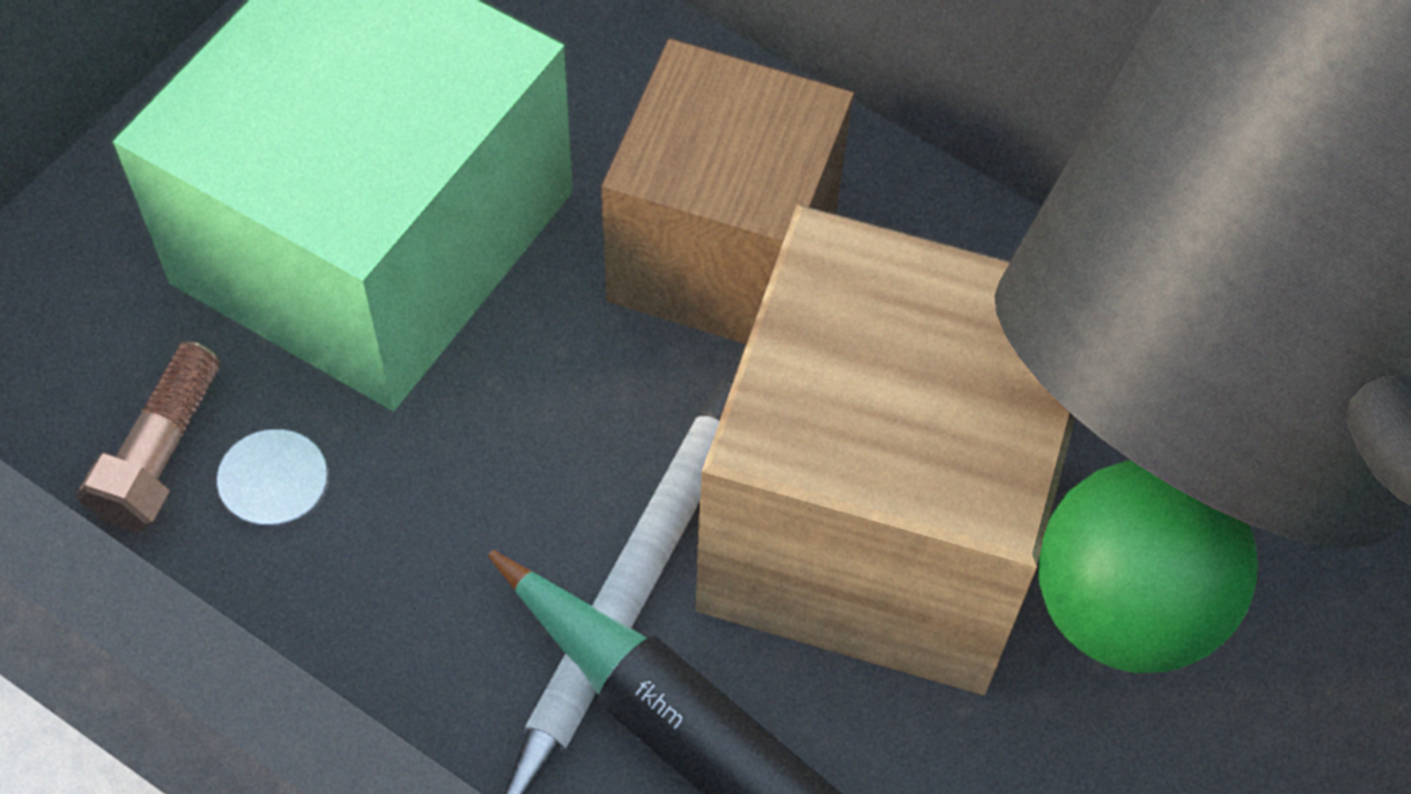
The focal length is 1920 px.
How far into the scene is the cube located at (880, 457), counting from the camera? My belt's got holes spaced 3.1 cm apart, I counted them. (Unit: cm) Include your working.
Real size ≈ 5.1 cm
Endpoints: (728, 400), (1055, 495)
Apparent size = √((1055 - 728)² + (495 - 400)²) = 341 px
Depth = focal length × real size / apparent size = 1920 × 5.1 / 341 = 28.7 cm
